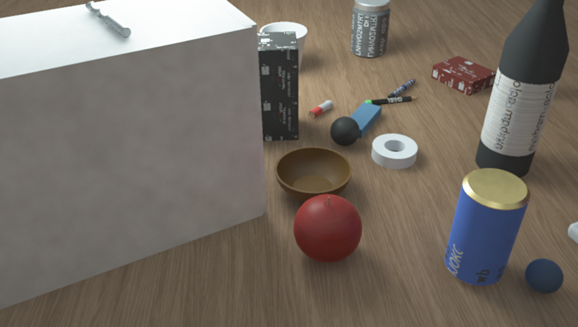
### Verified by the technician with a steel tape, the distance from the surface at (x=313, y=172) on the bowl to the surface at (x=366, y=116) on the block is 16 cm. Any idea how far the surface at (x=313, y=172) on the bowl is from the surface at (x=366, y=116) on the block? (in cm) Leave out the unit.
16

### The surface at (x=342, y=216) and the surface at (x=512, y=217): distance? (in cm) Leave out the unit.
16.9

